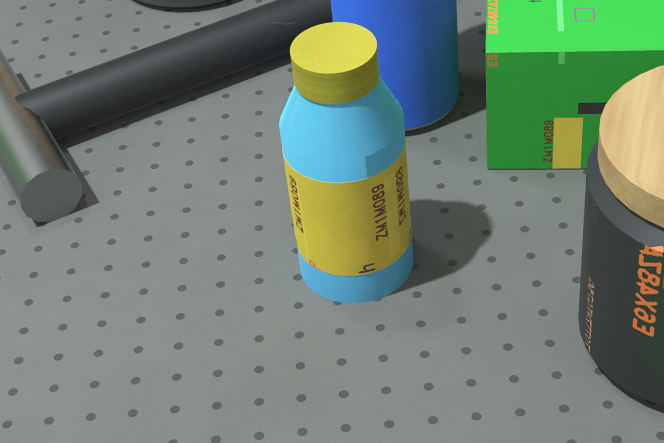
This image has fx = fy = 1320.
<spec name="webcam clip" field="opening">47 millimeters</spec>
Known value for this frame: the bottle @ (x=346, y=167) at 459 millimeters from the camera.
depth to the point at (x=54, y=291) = 525 millimeters
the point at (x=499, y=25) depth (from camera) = 525 millimeters
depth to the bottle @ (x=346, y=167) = 459 millimeters
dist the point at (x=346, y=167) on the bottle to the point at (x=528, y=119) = 109 millimeters
